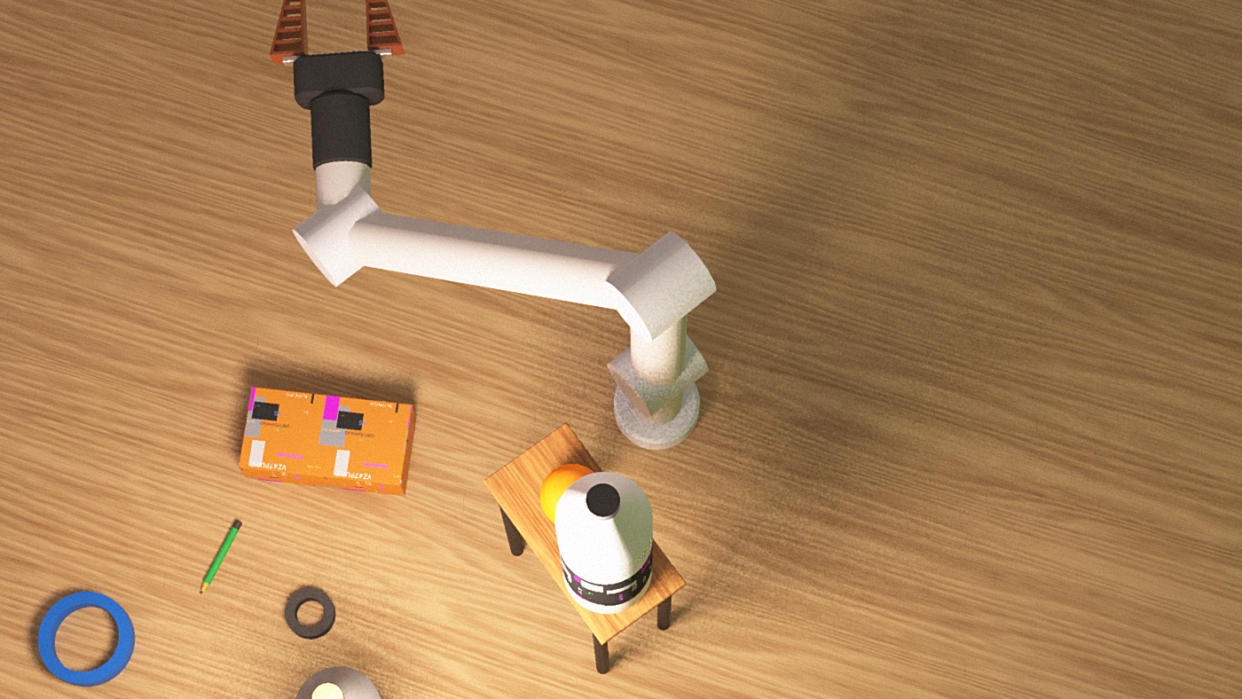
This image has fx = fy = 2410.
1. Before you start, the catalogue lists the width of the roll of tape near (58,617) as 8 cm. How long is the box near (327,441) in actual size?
14 cm
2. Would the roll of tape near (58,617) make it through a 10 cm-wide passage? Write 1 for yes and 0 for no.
1
